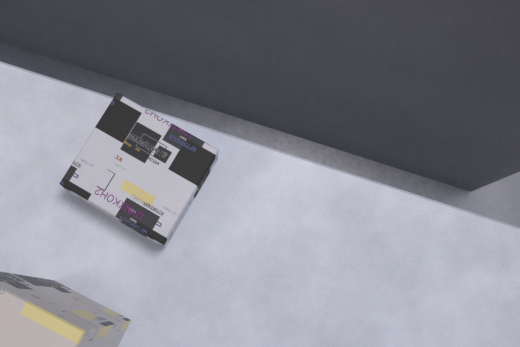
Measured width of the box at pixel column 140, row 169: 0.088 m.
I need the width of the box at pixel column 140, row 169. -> 0.088 m
